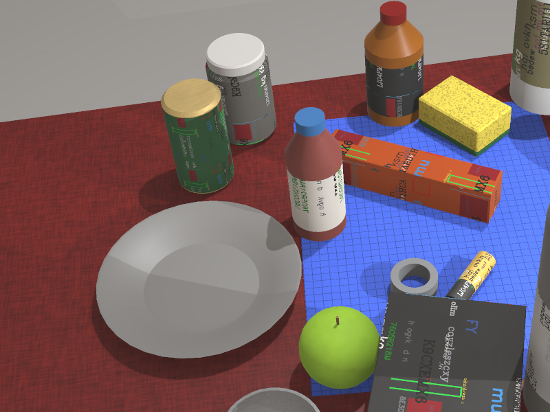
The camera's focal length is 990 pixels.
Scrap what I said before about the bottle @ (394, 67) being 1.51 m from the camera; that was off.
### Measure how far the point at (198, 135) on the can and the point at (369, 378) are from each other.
0.325 m

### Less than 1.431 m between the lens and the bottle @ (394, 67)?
yes

